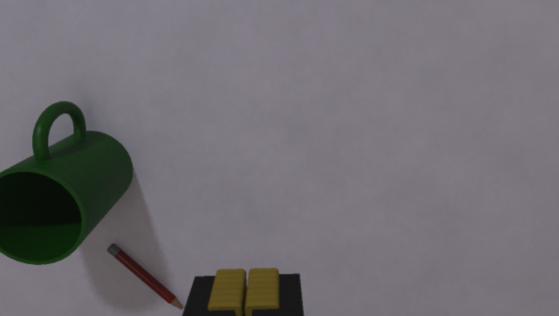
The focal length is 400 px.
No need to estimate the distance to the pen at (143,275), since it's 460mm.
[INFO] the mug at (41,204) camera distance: 387mm
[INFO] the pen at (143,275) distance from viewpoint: 460mm
